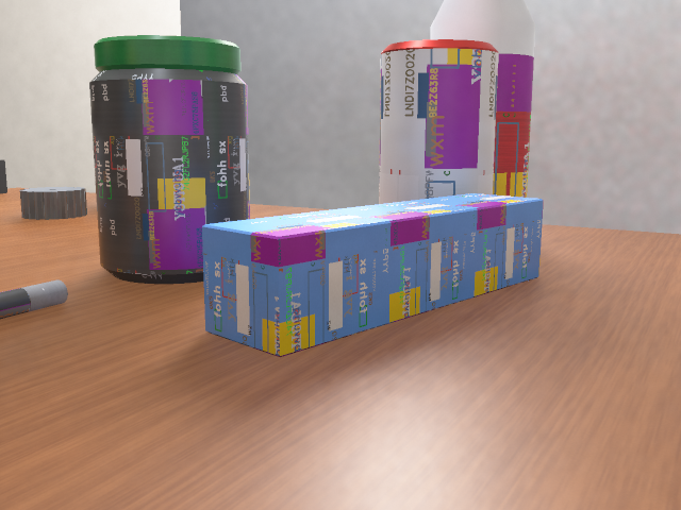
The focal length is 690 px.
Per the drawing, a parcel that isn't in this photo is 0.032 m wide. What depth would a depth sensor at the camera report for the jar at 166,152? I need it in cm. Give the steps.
True size ≈ 7.5 cm
Opposite edges: (94, 160), (248, 157)
Size in the image = √((248 - 94)² + (160 - 157)²) = 154 px
Depth = focal length × true size / size in the image = 690 × 7.5 / 154 = 33.6 cm
